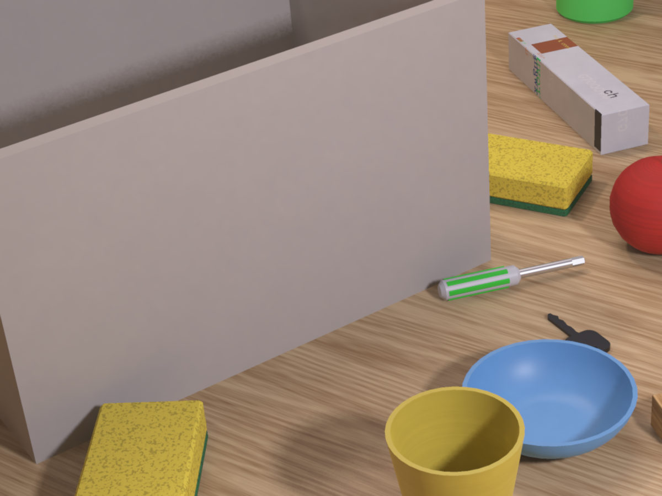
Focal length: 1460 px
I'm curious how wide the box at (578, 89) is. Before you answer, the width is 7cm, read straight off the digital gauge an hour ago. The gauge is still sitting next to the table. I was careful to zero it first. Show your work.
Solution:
Real span ~ 7.0 cm, as given
Answer: 7.0 cm
